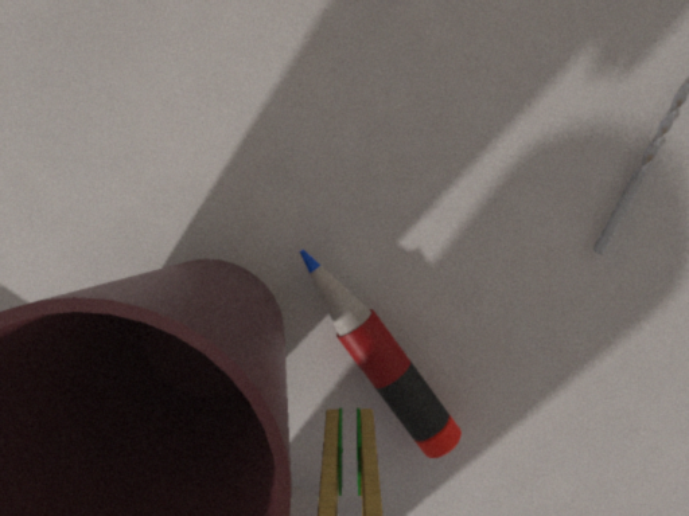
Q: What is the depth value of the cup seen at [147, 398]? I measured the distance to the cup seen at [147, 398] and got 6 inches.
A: 6 inches
